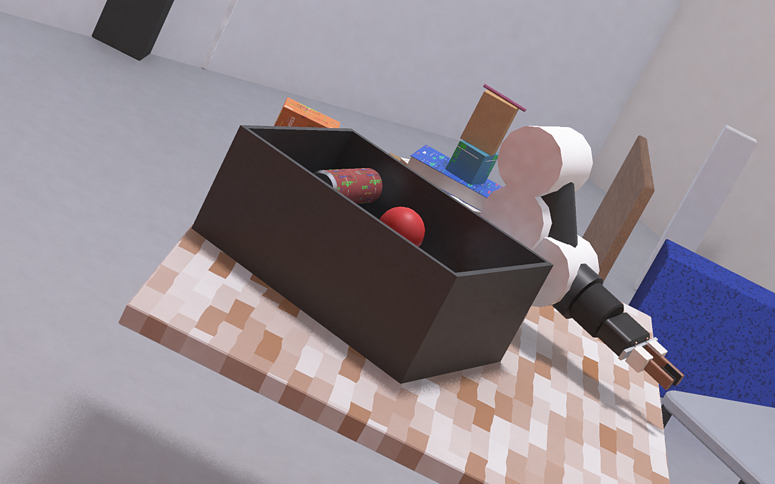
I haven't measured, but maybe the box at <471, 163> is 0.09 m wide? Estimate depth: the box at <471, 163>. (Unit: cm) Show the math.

True size ≈ 7.1 cm
Edges: (453, 153), (490, 172)
Size in the image = √((490 − 453)² + (172 − 153)²) = 42 px
Focal length ≈ 1750 px
Distance from the camera = focal length × true size ÷ size in the image = 1750 × 7.1 ÷ 42 = 295.8 cm
